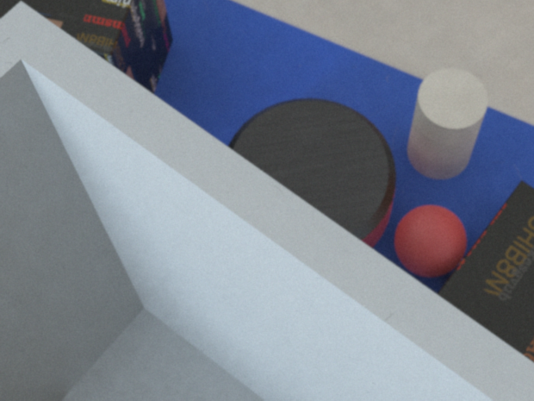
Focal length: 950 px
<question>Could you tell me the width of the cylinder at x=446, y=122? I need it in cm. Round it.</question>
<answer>3 centimeters, roughly.</answer>
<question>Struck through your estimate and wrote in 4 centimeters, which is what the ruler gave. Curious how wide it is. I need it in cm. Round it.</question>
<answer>4 centimeters wide.</answer>
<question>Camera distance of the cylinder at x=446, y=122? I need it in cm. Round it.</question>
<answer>56 centimeters from the camera.</answer>
